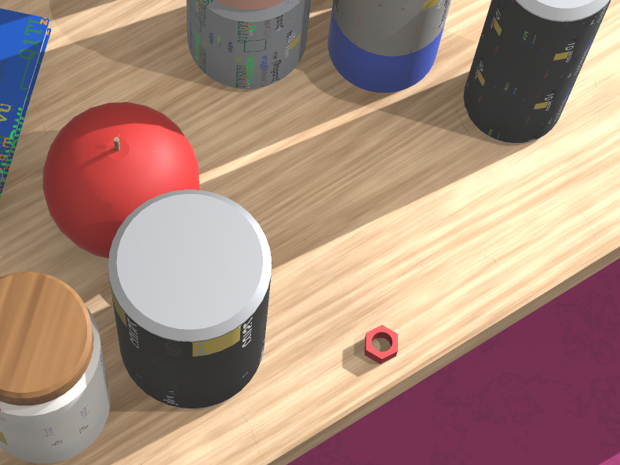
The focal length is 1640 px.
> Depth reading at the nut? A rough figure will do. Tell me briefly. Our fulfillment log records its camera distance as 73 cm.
73 cm from the camera.
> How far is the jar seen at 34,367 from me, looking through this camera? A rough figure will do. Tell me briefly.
It's 63 cm away.
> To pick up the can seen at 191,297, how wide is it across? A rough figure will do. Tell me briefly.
6 cm wide.
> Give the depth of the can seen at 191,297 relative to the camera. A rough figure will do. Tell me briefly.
The camera is 64 cm from the can seen at 191,297.
